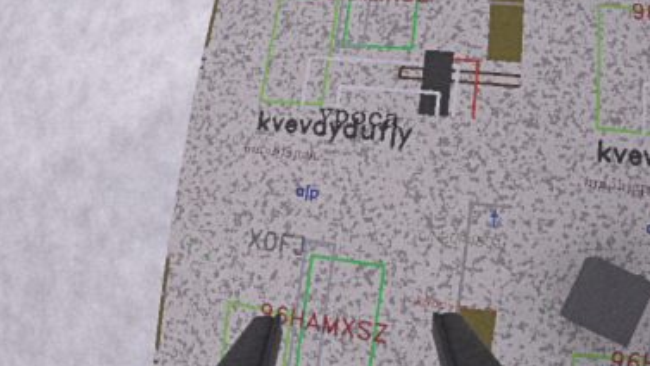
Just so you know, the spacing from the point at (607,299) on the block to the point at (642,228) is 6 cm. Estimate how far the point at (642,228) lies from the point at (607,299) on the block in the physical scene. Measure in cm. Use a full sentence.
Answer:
The 3D distance between the point at (607,299) on the block and the point at (642,228) comes to 6 cm.
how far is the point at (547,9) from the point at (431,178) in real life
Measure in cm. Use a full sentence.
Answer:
Measured in 3D, the distance from the point at (431,178) to the point at (547,9) is 13 cm.
